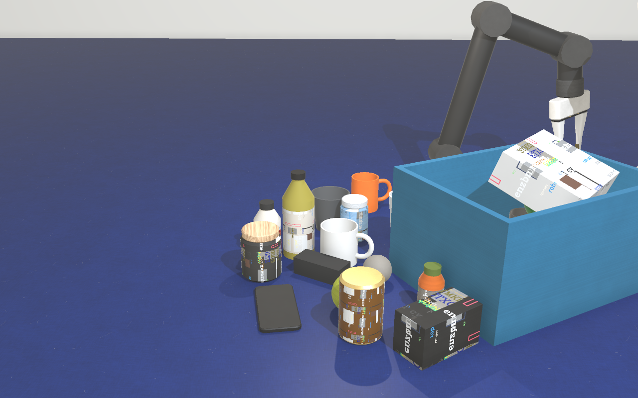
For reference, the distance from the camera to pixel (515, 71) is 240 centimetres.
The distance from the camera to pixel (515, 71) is 240 centimetres.
